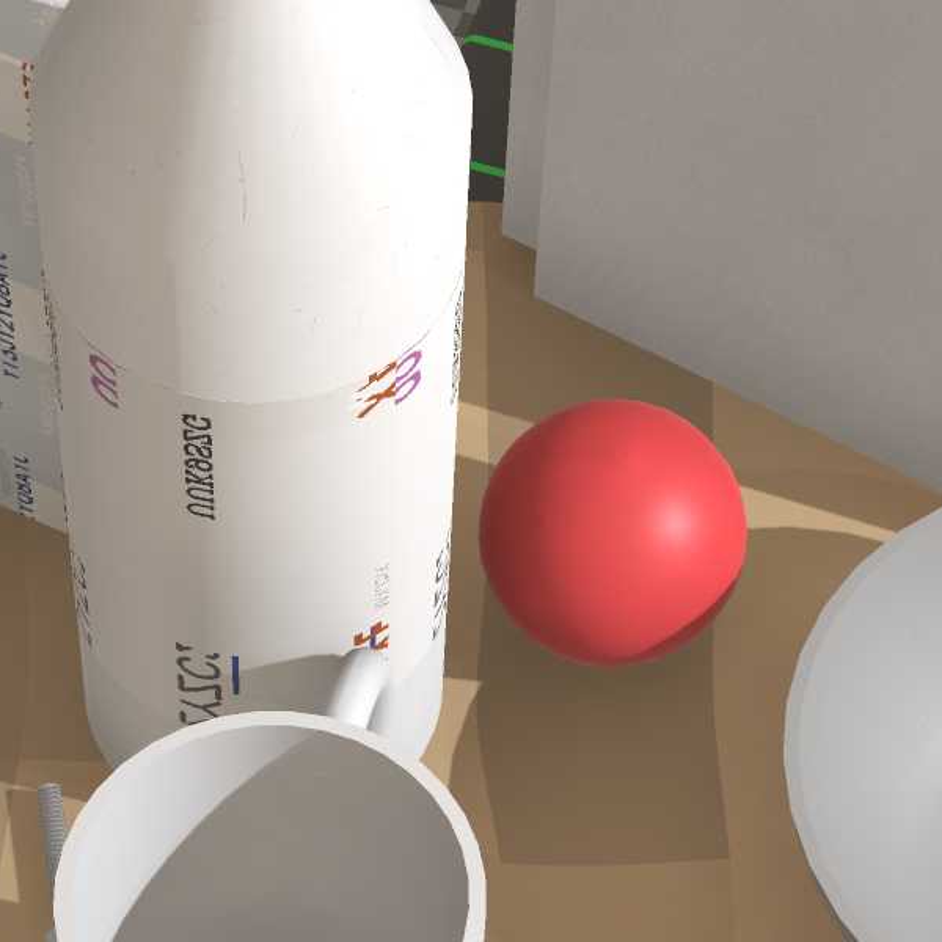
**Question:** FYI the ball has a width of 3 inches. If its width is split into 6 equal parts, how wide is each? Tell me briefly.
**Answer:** It works out to 0.5 inches.

